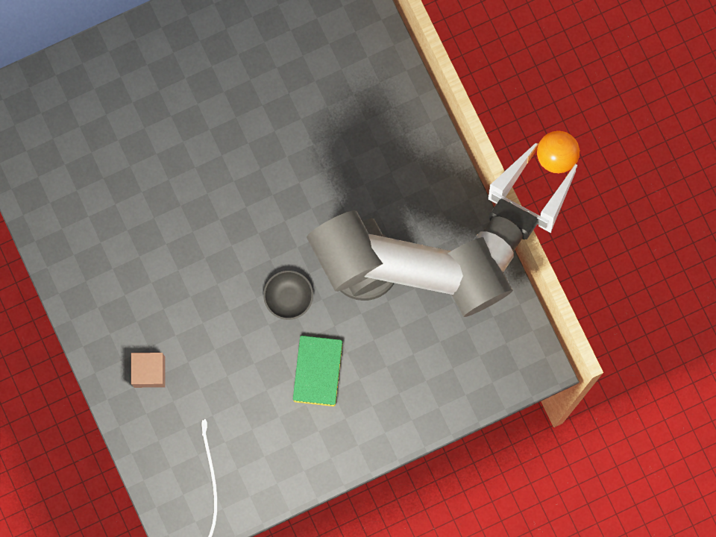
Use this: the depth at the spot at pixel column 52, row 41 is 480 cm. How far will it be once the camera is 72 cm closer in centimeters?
408
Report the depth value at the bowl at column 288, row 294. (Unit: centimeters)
473
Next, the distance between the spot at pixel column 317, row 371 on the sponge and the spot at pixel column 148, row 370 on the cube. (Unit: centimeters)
33
